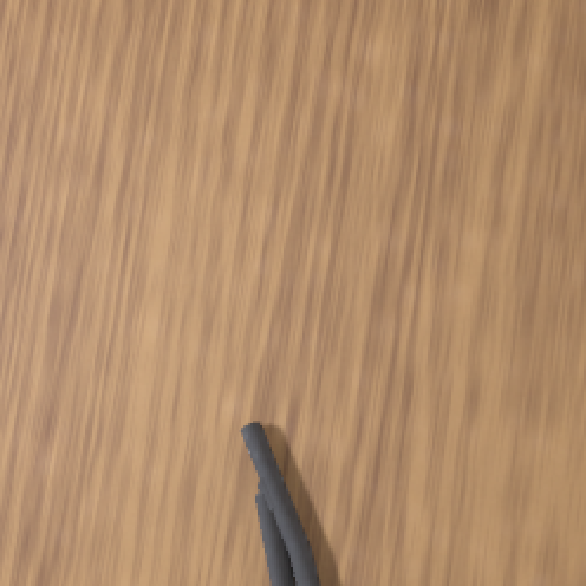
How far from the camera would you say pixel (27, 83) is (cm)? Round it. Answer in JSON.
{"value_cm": 27}
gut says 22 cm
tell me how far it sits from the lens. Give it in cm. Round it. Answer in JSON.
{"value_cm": 27}
